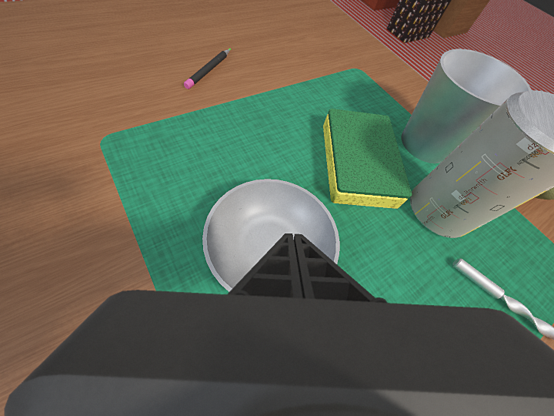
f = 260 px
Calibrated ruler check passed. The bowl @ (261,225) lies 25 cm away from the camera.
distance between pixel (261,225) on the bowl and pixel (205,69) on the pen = 24.4 cm
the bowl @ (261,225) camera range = 25 cm
